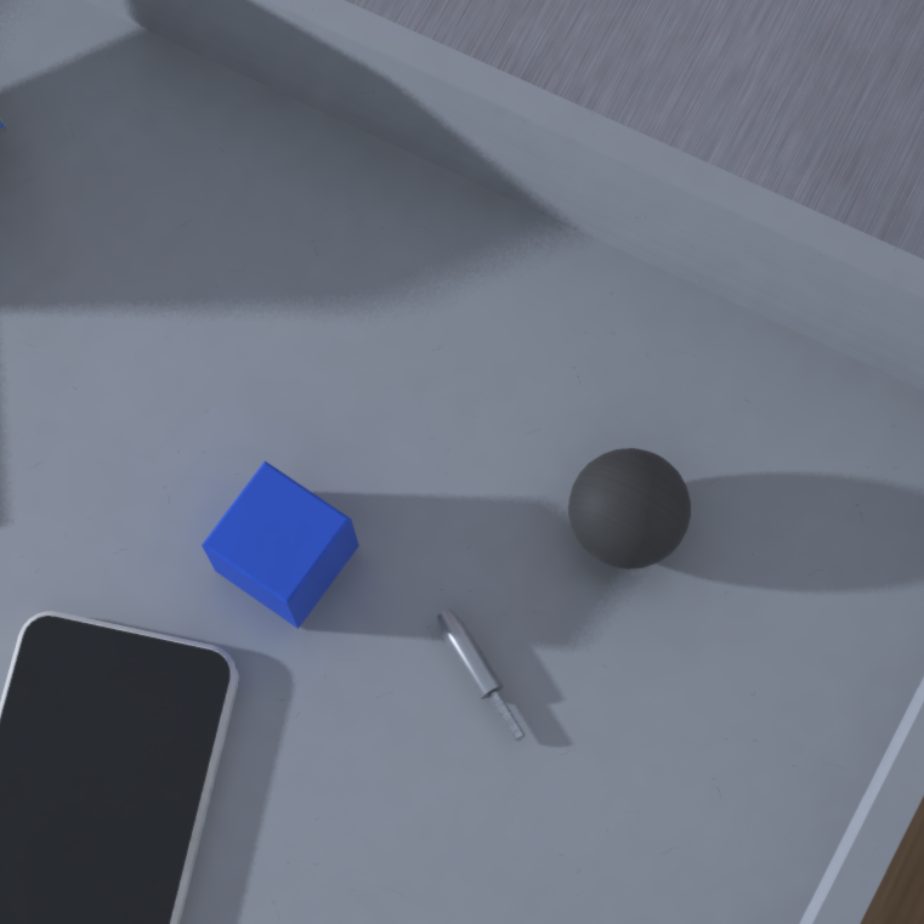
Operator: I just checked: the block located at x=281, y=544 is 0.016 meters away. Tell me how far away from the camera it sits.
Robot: About 0.734 meters, going by the photo. Is 0.016 meters a typo?
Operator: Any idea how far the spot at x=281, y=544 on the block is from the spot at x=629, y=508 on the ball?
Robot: Looks like 0.113 meters.
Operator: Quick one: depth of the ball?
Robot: It's 0.718 meters away.
